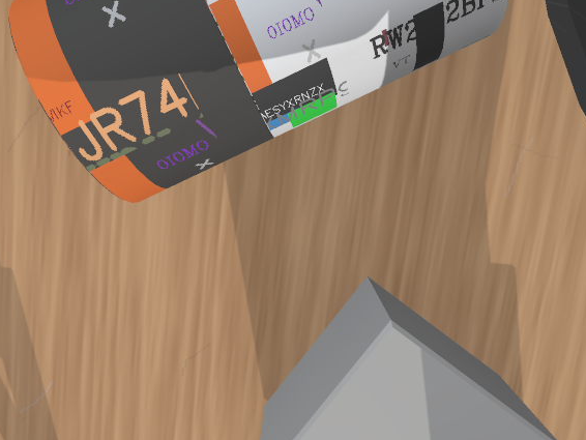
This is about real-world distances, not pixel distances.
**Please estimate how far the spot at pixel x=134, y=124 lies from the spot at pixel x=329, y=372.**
4.7 cm.

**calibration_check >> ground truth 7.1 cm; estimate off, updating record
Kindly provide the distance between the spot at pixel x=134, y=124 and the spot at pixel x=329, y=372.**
7.1 cm.

